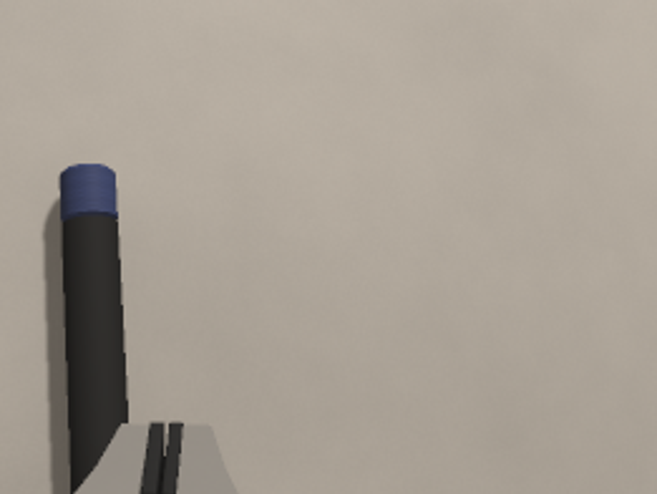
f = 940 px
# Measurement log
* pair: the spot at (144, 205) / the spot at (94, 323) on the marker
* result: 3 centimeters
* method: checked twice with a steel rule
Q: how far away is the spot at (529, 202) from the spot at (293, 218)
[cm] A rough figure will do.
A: 6
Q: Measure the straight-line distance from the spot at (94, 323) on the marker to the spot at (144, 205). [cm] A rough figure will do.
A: 3
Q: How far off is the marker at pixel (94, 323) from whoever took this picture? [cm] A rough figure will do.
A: 16
